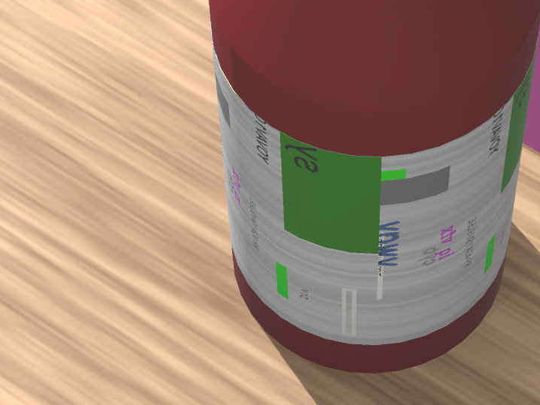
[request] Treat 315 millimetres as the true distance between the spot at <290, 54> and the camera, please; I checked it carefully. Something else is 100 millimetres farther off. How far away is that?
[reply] 415 millimetres.
